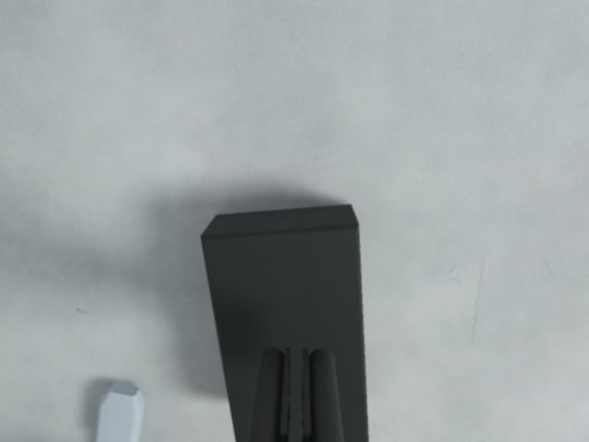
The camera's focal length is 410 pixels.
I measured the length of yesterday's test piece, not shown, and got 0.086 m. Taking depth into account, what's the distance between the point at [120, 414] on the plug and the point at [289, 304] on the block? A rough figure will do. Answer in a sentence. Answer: The Euclidean distance from the point at [120, 414] on the plug to the point at [289, 304] on the block measures 0.09 m.
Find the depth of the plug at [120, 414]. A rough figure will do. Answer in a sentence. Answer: Seen from the camera, the plug at [120, 414] lies at a depth of 0.16 m.
